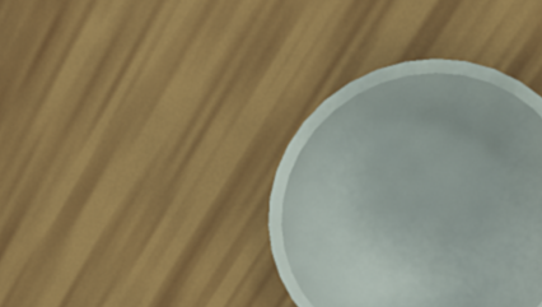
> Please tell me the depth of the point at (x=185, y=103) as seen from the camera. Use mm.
About 168 mm.
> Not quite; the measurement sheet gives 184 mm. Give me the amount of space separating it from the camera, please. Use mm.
Based on your figure, 184 mm.
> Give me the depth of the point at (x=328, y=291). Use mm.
The depth is 176 mm.
